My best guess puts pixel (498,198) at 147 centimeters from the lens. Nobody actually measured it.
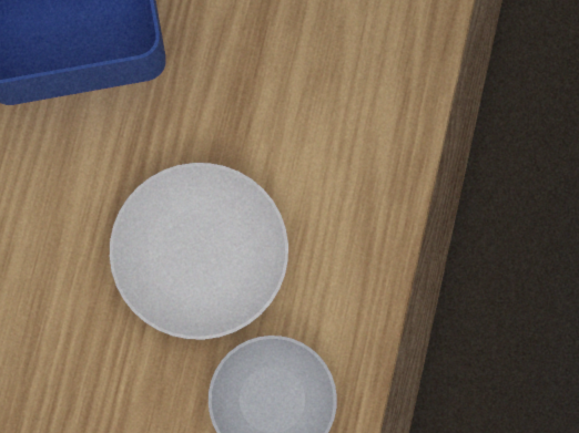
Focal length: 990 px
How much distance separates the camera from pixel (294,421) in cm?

94.2 cm

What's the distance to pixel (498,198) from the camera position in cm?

151.6 cm

